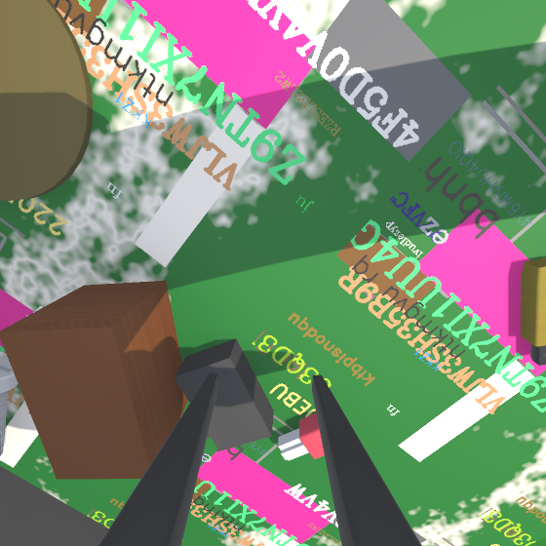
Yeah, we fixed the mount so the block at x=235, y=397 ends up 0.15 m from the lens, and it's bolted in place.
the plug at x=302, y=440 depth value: 0.16 m
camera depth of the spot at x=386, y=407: 0.17 m
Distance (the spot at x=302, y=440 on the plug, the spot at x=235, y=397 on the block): 0.04 m
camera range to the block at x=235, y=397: 0.15 m
